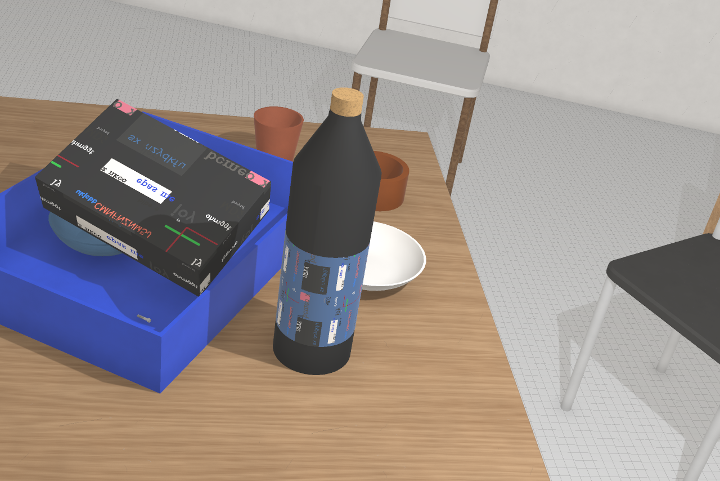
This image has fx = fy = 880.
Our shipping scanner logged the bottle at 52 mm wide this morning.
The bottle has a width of 52 mm.
